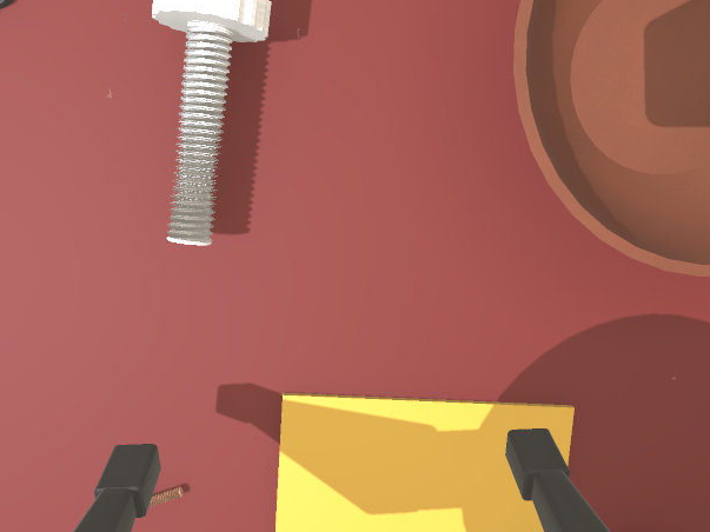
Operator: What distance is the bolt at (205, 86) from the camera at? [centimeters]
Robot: 16 cm
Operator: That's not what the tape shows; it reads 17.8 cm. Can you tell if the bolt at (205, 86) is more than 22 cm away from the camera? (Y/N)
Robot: N
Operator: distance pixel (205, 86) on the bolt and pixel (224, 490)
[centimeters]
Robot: 13.1 cm
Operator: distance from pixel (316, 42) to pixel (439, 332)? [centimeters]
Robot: 10.1 cm
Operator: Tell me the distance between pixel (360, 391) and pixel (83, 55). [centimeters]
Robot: 13.7 cm
